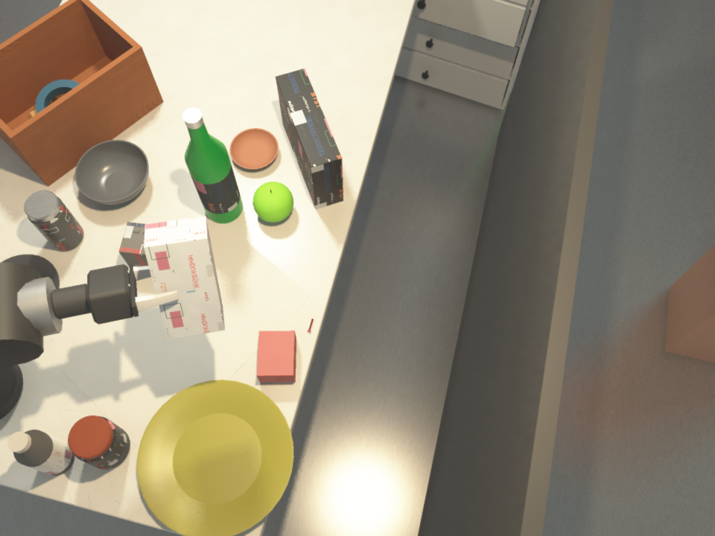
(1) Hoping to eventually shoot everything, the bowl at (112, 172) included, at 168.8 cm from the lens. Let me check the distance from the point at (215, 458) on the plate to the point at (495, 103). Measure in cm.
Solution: 187.2
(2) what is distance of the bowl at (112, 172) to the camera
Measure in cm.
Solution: 143.2
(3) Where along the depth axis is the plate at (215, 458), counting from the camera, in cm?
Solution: 119.5
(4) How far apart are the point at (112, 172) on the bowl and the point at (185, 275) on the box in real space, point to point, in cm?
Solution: 55.8
